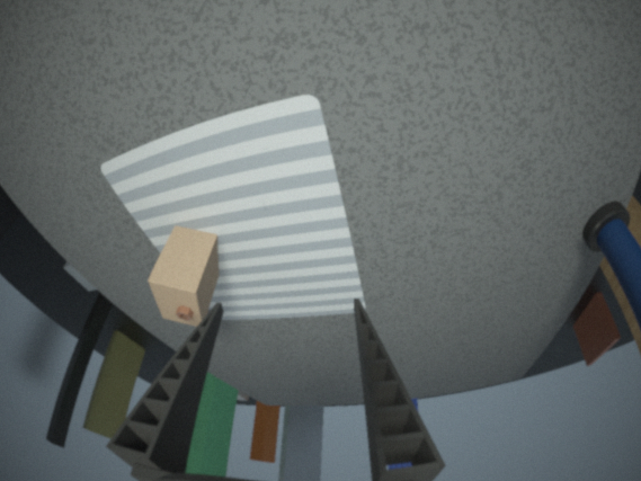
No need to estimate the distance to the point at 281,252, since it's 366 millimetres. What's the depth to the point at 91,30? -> The camera is 168 millimetres from the point at 91,30.
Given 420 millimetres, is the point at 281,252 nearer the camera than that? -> Yep.
